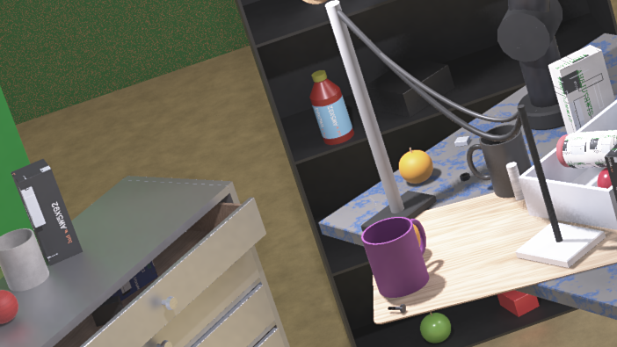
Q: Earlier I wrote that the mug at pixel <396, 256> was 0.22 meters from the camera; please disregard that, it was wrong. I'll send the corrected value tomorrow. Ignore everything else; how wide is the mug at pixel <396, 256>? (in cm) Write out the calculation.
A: Distance: about 402.5 cm
Edges: (370, 265), (425, 247)
Apparent size = sqrt((425 - 370)^2 + (265 - 247)^2) = 58 px
Focal length: about 2420 px
Real size = distance * apparent size / focal length = 402.5 * 58 / 2420 = 9.6 cm
